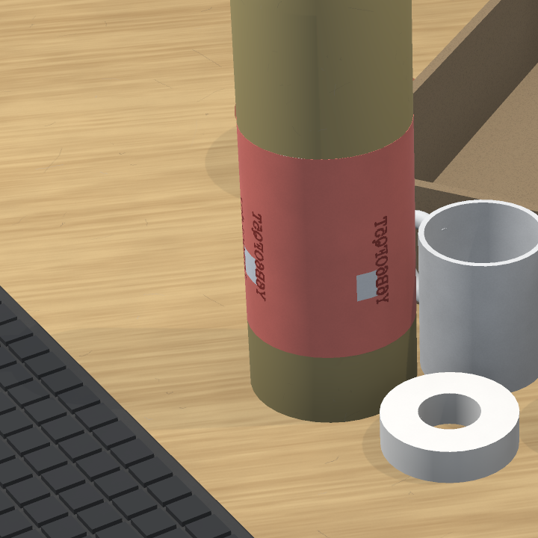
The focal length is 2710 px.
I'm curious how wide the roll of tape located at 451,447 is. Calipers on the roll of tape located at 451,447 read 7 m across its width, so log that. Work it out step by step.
7 m can't be right, so I'll go by the picture.
Distance from the camera ≈ 135.6 cm
Opposite edges: (379, 427), (518, 427)
Size in pixels = 518 − 379 = 139 px
Physical size = distance from the camera × size in pixels / focal length = 135.6 × 139 / 2710 = 7.0 cm
